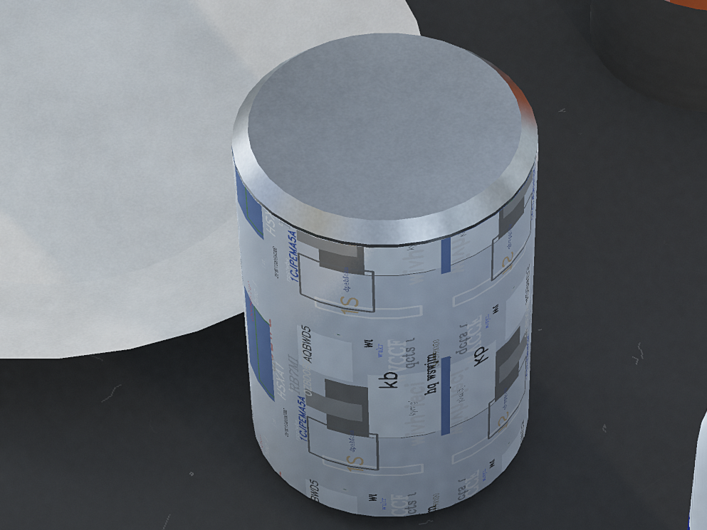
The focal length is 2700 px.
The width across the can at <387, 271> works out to 7.2 centimeters.
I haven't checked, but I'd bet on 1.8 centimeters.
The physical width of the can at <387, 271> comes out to 7.2 centimeters.
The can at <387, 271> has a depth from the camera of 63.4 centimeters.
